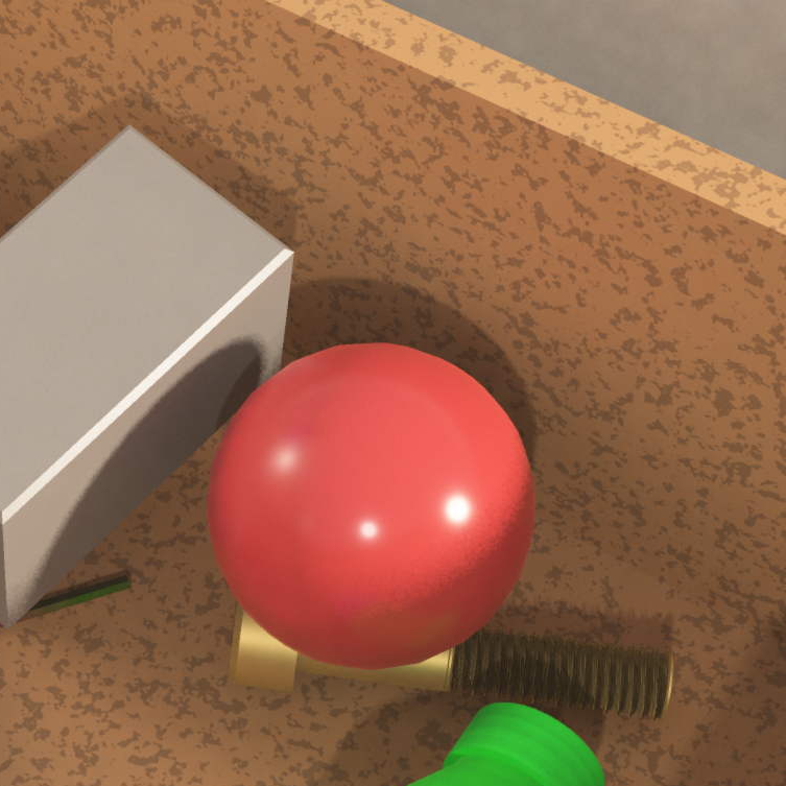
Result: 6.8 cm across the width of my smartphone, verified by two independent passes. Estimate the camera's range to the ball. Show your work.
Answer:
Real size ≈ 6.5 cm
Edge pixels: (243, 608), (498, 404)
Size in the image = √((498 - 243)² + (608 - 404)²) = 327 px
Focal length ≈ 2890 px
Depth = focal length × real size / size in the image = 2890 × 6.5 / 327 = 57.4 cm
